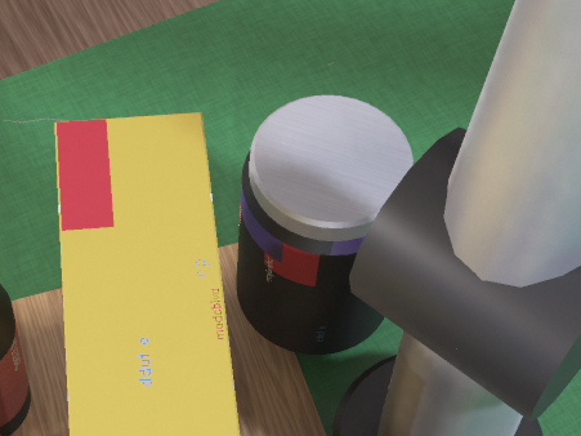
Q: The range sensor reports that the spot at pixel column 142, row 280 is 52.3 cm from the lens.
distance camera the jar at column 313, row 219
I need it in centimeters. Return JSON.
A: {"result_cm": 62.8}
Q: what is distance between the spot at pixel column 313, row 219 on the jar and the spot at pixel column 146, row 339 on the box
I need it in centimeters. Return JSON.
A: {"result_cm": 14.1}
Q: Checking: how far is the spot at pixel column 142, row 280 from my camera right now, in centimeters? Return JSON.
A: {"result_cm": 52.3}
